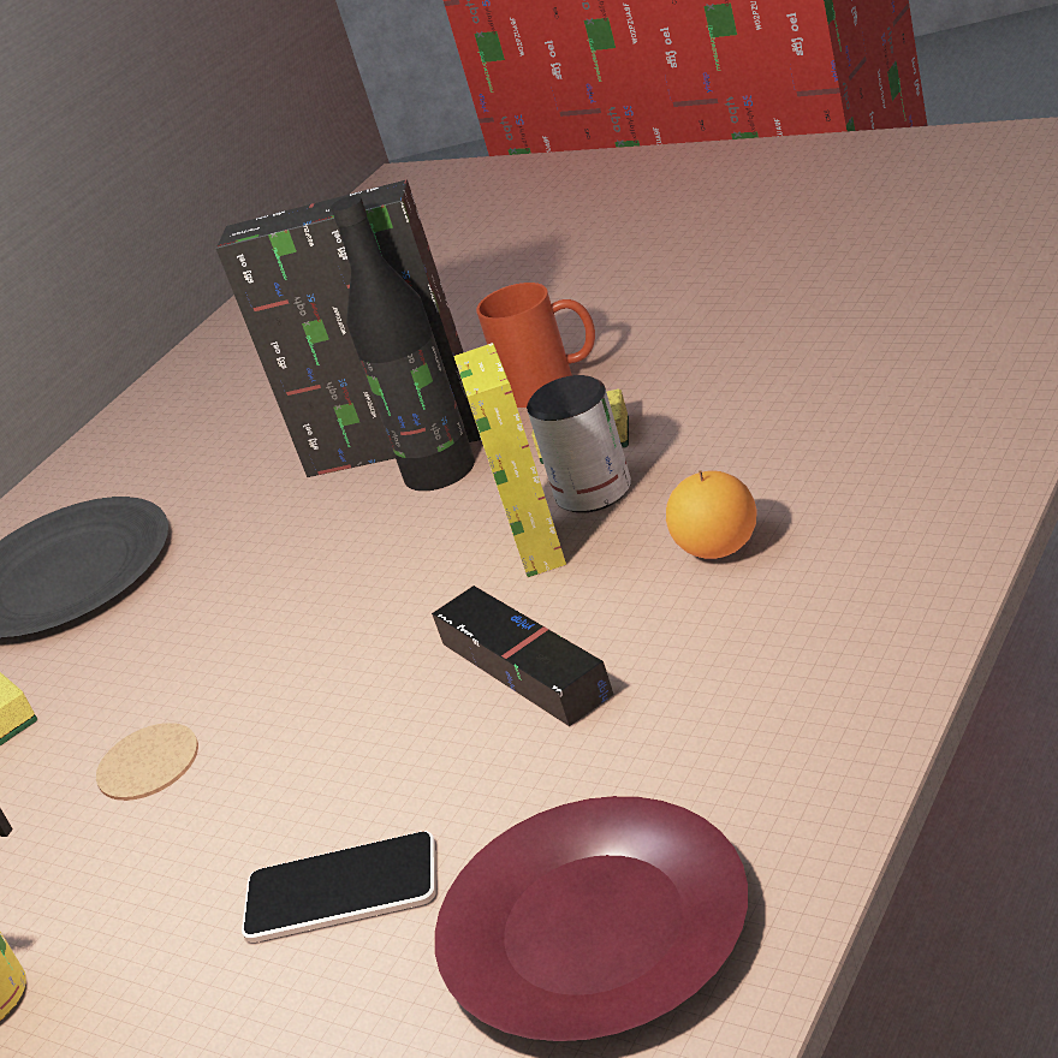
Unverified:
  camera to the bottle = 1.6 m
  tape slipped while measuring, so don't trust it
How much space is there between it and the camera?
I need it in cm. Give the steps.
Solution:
Physical size ≈ 30.8 cm
Endpoints: (345, 197), (443, 487)
Apparent size = √((443 - 345)² + (487 - 197)²) = 306 px
Focal length ≈ 1680 px
Depth = focal length · physical size / apparent size = 1680 · 30.8 / 306 = 169.1 cm
